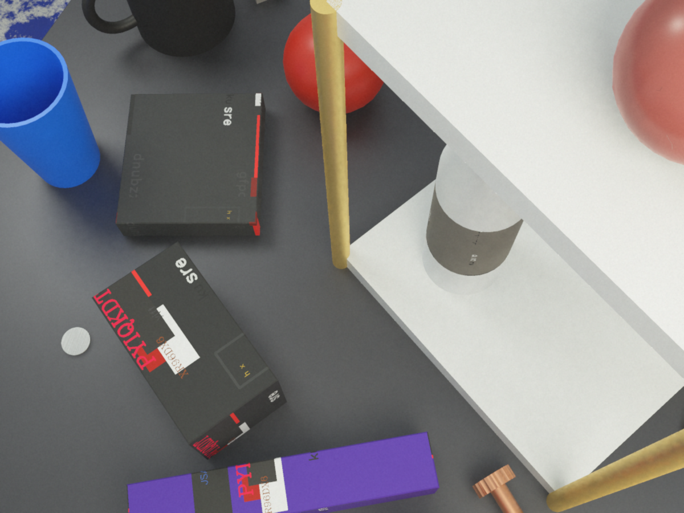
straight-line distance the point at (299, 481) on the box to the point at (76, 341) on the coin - 205 millimetres.
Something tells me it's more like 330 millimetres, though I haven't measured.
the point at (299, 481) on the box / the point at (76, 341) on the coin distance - 205 millimetres.
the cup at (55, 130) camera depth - 571 millimetres.
